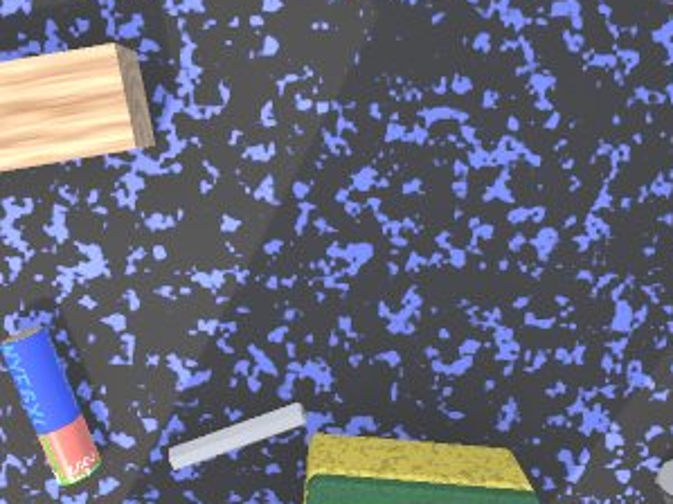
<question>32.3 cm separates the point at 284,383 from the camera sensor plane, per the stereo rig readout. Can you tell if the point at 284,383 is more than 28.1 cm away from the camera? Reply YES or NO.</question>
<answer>YES.</answer>
